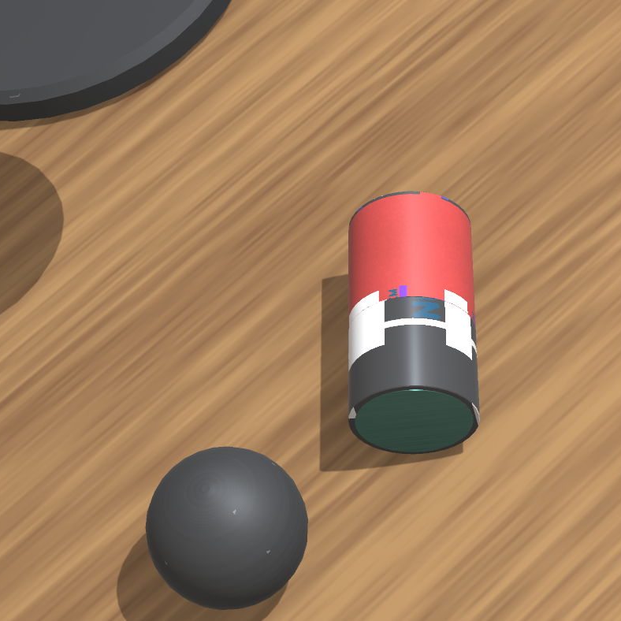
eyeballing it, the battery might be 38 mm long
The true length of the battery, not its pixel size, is 68 mm.
